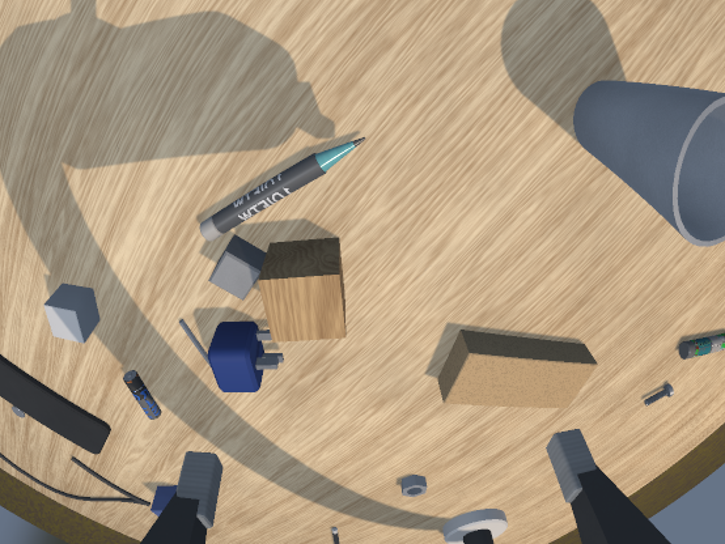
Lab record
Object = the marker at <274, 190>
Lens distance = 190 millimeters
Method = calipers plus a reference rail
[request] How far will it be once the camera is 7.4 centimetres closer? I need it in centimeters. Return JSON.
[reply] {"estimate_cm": 11.6}
